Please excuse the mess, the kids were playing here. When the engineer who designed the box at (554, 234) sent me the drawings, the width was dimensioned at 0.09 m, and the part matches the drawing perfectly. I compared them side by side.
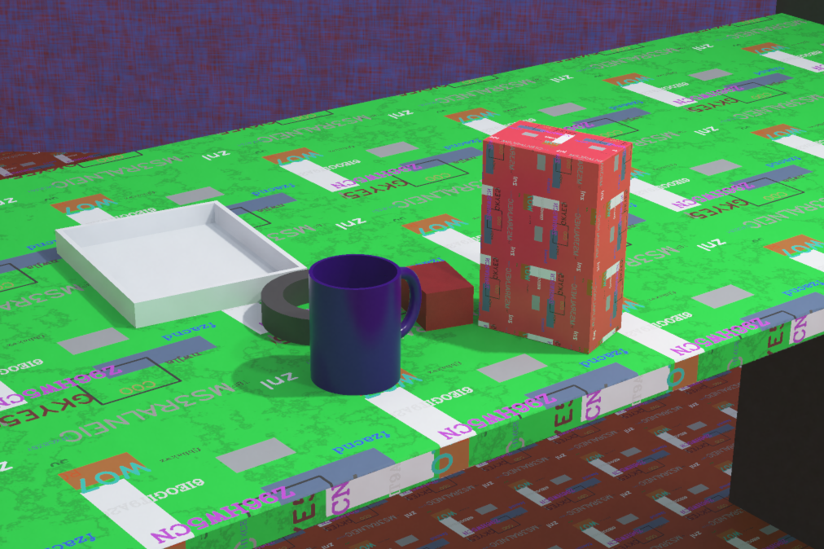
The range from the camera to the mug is 1.03 m.
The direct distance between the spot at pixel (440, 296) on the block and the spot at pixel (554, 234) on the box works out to 0.09 m.
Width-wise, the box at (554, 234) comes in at 0.09 m.
